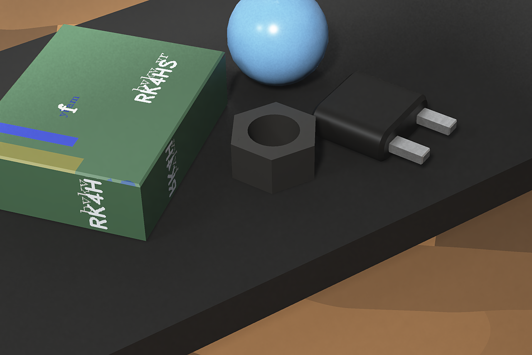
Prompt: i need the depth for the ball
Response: 514mm

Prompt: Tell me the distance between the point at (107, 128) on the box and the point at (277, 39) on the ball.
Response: 83mm

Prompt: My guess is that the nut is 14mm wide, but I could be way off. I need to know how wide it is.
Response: 32mm

